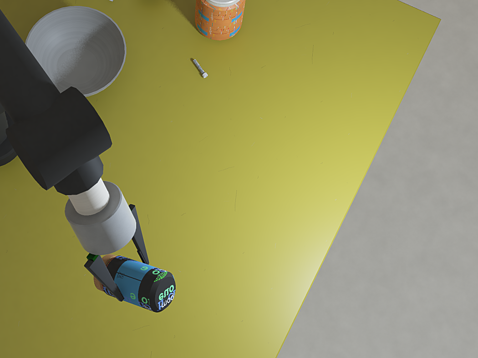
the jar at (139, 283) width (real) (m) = 0.06
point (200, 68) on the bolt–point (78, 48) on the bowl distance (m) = 0.23
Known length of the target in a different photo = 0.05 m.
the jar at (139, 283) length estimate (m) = 0.1
